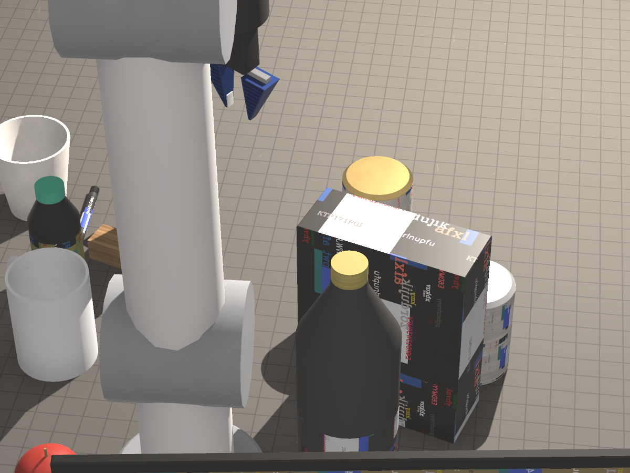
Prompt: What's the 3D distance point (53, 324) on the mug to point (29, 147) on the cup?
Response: Approximately 0.324m.

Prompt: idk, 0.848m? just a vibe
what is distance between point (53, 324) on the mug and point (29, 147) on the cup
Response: Approximately 0.324m.

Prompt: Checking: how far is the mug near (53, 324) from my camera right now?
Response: Approximately 1.641m.

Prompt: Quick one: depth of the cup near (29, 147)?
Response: Approximately 1.899m.

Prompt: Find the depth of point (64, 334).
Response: Approximately 1.653m.

